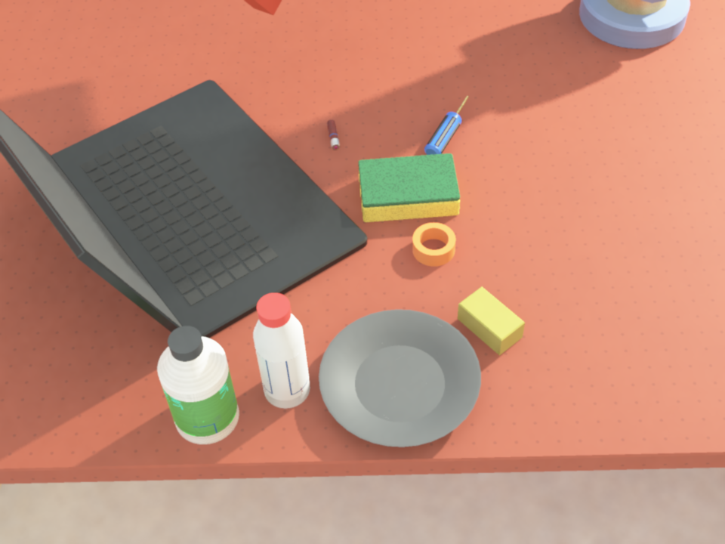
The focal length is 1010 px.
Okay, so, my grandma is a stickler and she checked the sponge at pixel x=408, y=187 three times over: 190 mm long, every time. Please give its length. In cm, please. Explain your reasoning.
Real size ≈ 19.0 cm (your figure)
So the length is 19.0 cm.
